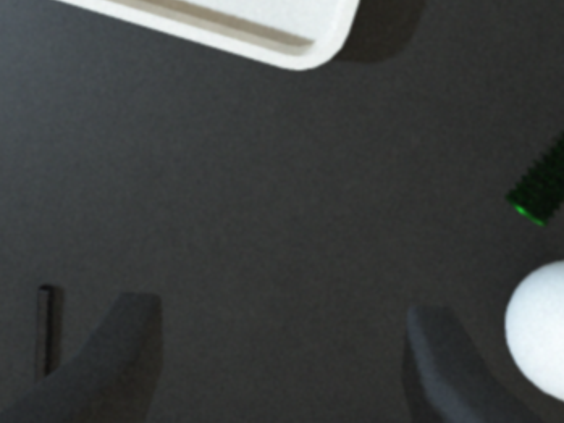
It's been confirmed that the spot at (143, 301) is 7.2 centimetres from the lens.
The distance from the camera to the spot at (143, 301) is 7.2 centimetres.
